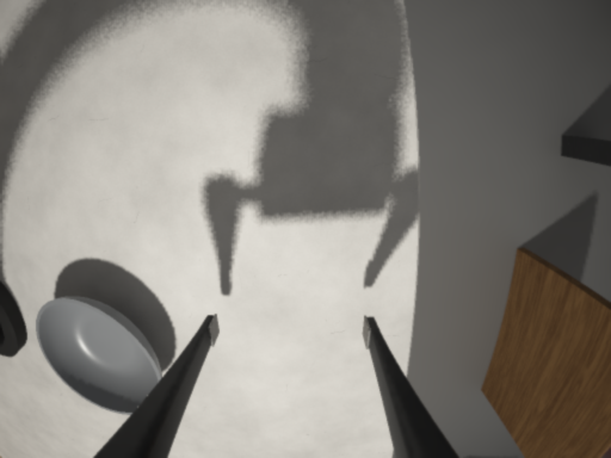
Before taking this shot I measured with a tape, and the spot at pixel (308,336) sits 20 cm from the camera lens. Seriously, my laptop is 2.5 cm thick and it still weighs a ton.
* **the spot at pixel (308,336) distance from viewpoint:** 20 cm
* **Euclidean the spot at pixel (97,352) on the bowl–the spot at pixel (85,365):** 2 cm
